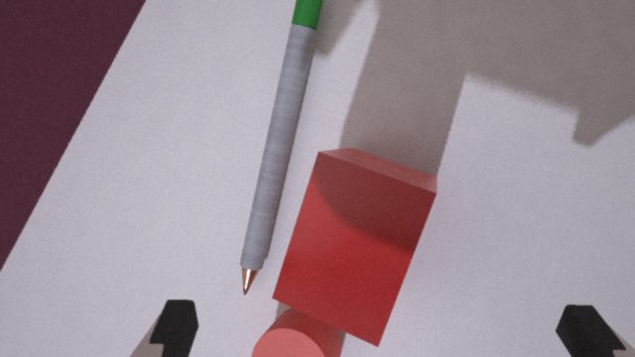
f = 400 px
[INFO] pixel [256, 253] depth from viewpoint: 17 cm
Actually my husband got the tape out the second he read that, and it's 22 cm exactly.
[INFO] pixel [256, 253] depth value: 22 cm
